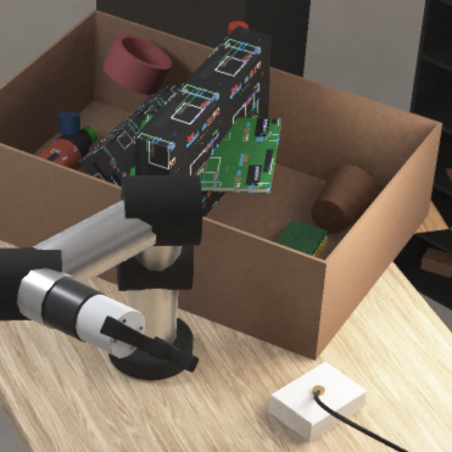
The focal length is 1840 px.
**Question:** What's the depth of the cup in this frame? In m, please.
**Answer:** 2.72m

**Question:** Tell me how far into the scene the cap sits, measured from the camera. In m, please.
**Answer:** 2.83m

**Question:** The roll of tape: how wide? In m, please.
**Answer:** 0.09m

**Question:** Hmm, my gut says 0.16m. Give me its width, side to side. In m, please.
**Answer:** 0.09m

